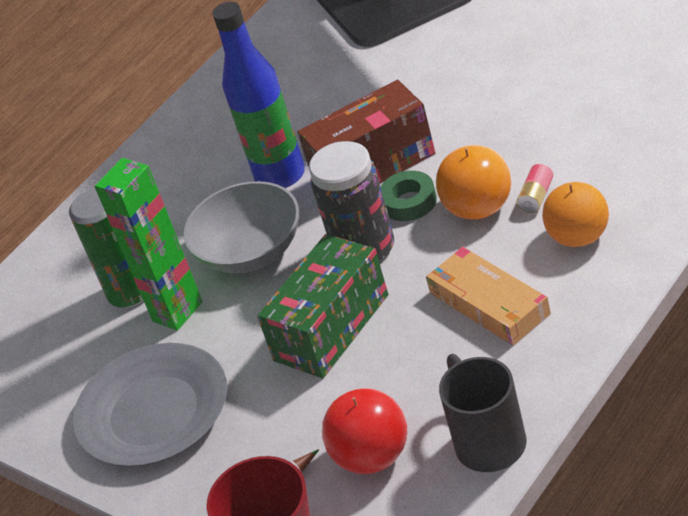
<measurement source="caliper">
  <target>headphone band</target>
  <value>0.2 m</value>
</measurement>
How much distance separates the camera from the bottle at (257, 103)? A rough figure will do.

1.8 m

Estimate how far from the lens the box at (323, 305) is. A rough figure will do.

1.7 m

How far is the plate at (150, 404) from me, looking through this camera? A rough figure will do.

1.7 m

